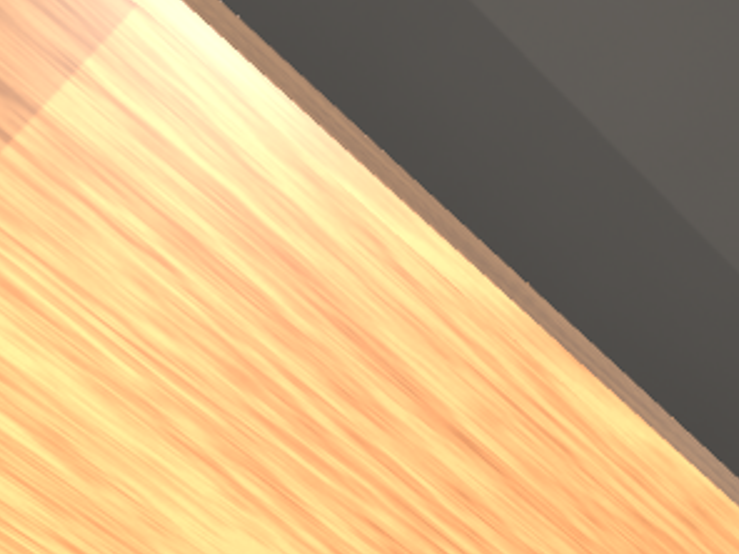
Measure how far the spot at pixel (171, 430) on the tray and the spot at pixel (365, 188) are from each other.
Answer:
Approx. 4.9 cm
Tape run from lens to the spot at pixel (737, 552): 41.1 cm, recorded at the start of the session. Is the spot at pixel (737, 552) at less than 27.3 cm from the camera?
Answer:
No
